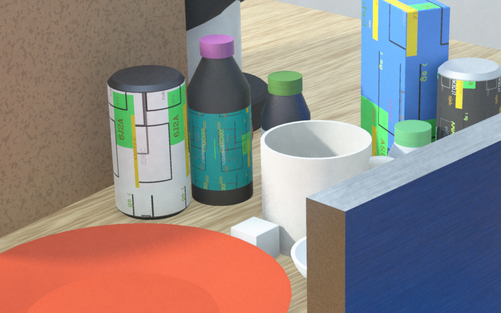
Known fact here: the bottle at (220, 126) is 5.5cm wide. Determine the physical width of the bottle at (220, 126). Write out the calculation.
True size ~ 5.5 cm (as stated)
So the width is 5.5 cm.
